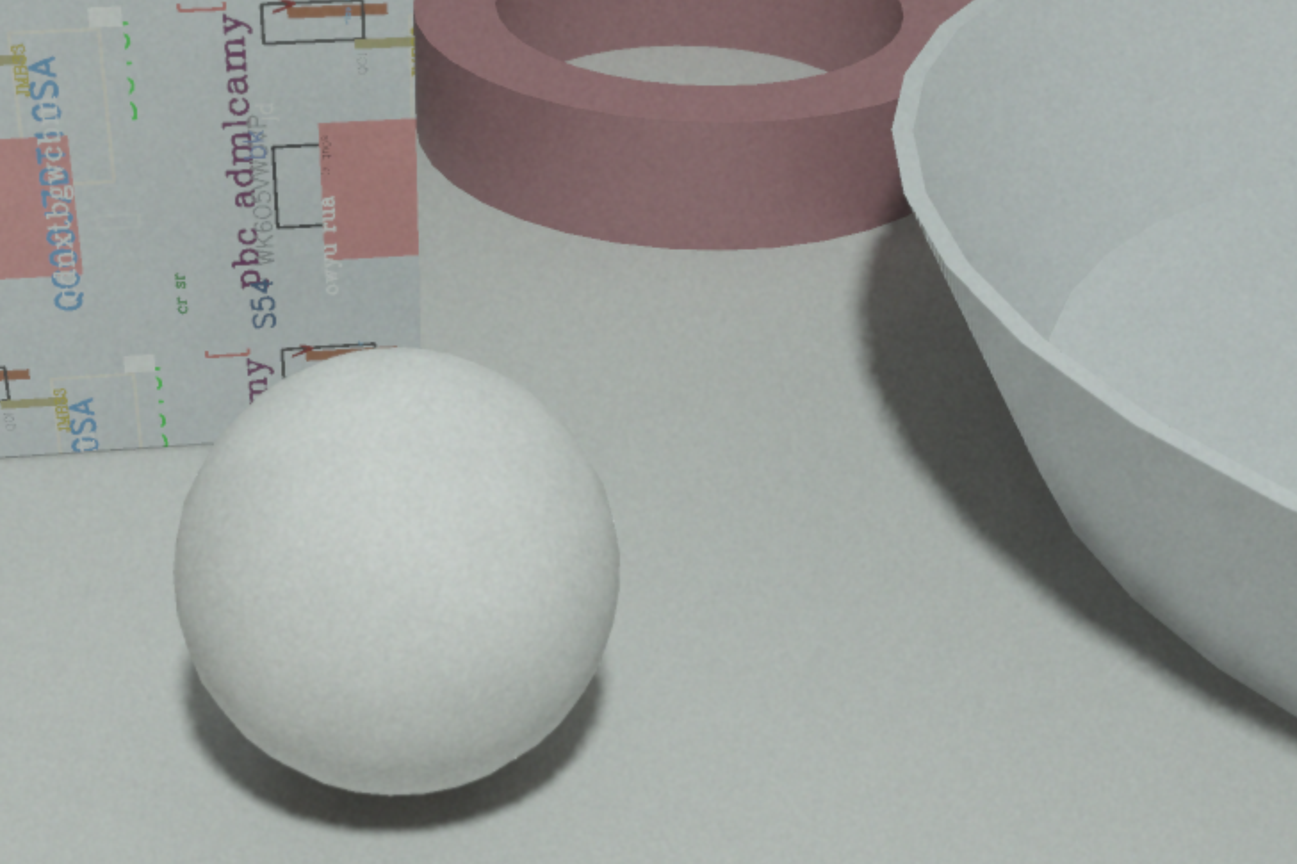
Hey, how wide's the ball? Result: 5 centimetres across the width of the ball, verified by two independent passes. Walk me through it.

Actual size: about 5.0 cm (from the question)
Answer: 5.0 cm
